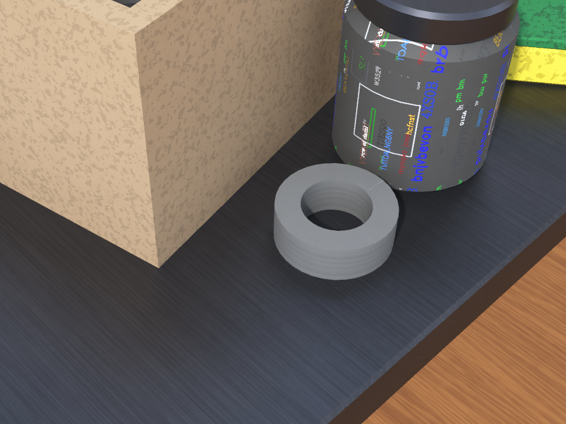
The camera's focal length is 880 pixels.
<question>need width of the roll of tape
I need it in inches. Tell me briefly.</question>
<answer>I'd estimate 2.1 inches.</answer>
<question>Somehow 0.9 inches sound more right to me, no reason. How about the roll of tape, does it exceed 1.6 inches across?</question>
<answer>yep</answer>
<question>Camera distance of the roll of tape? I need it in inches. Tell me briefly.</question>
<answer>That's 14.5 inches.</answer>
